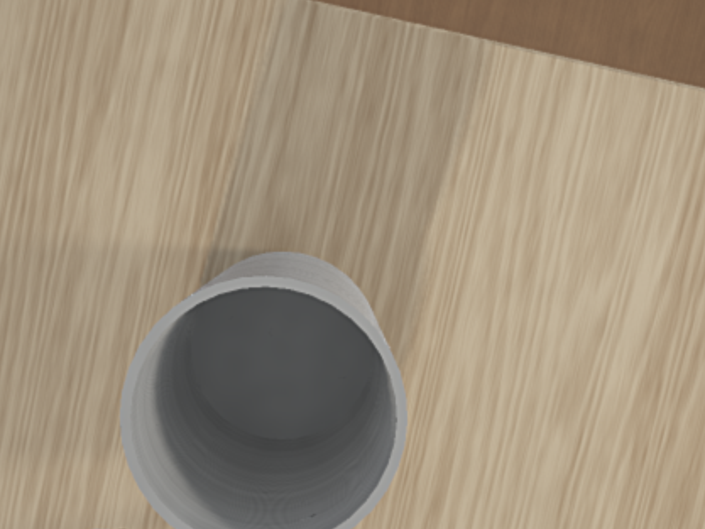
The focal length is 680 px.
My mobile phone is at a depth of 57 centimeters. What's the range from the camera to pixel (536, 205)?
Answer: About 28.5 centimeters.
